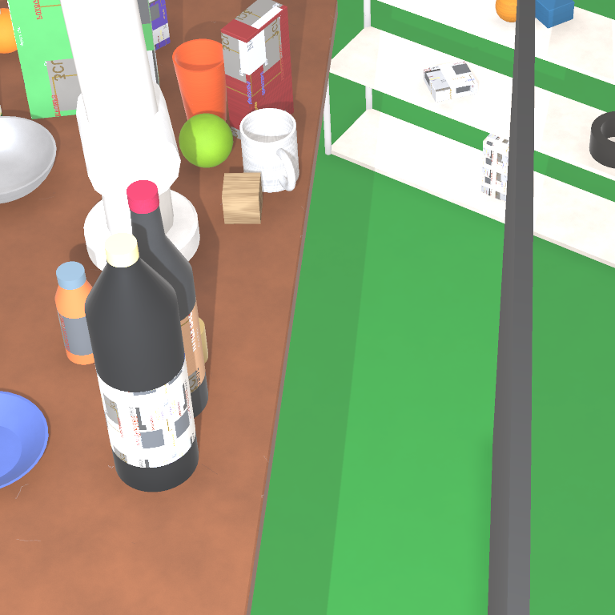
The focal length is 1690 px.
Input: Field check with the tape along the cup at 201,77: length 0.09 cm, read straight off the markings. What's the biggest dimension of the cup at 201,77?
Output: 0.09 cm can't be right. It looks like about 0.09 m.
